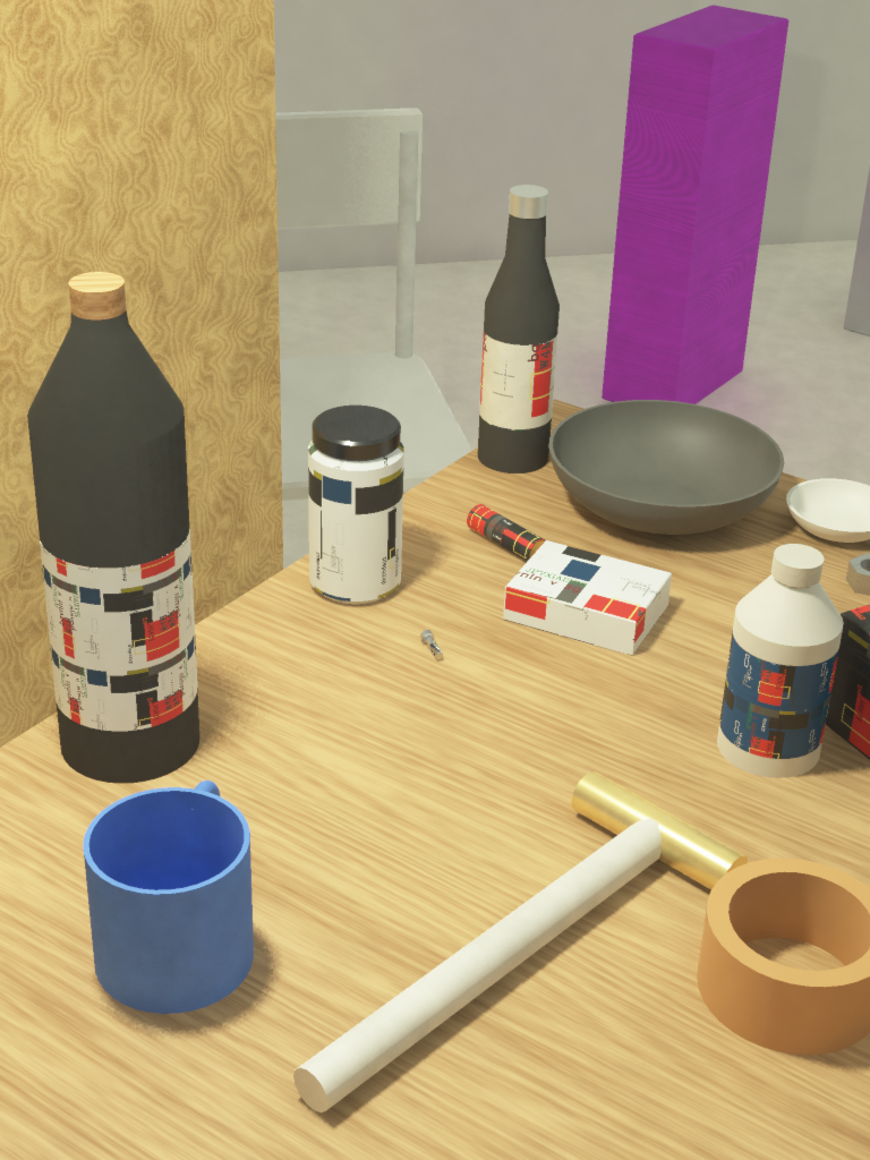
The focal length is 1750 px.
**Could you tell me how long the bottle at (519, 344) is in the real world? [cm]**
approx. 23.6cm

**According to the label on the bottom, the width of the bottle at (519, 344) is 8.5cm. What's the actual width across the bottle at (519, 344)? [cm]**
8.5cm

